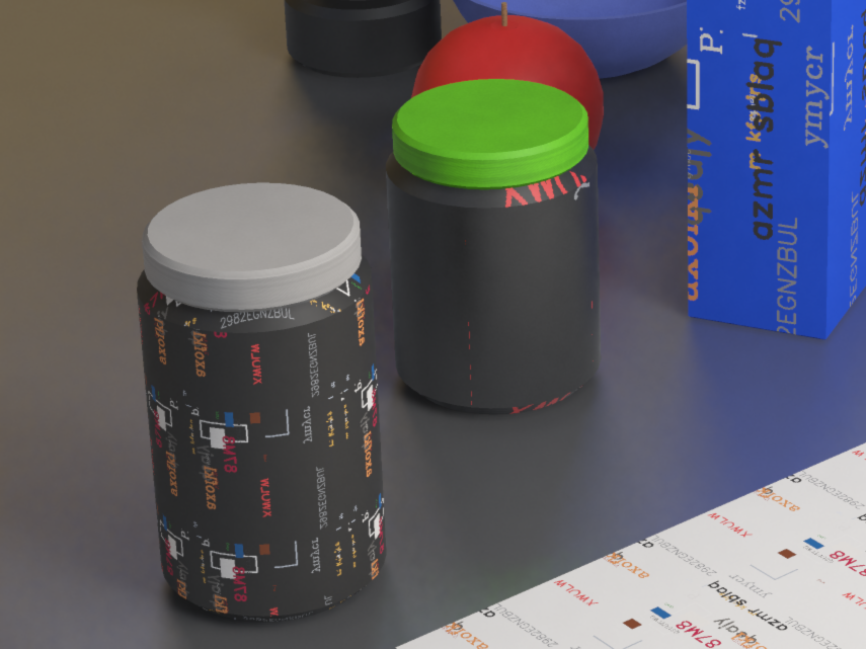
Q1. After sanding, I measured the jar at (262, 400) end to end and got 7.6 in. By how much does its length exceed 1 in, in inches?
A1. 6.6

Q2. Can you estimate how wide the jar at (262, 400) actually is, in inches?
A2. 3.9

